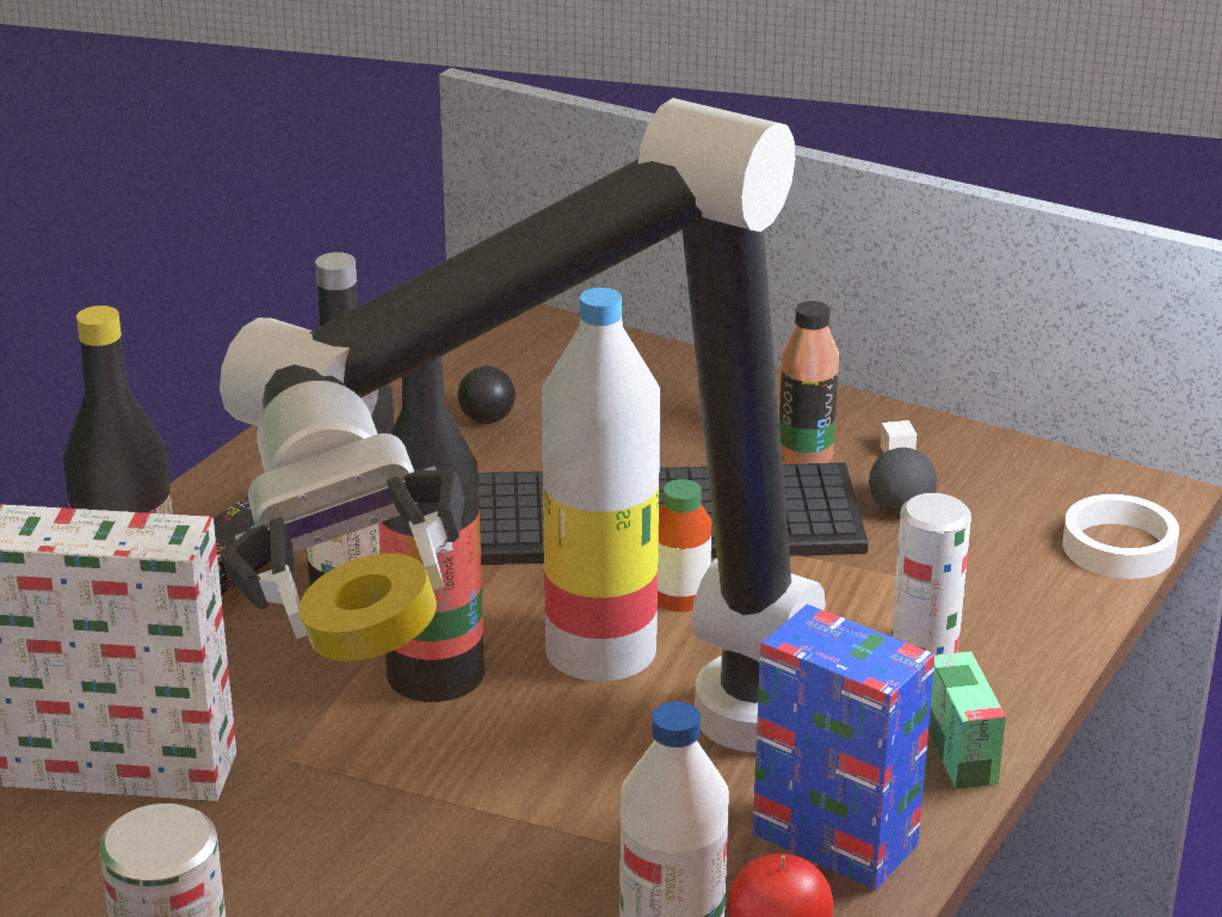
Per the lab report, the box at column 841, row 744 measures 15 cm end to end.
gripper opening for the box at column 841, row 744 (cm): 10
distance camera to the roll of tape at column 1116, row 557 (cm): 166
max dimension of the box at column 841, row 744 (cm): 15
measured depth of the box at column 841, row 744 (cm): 135
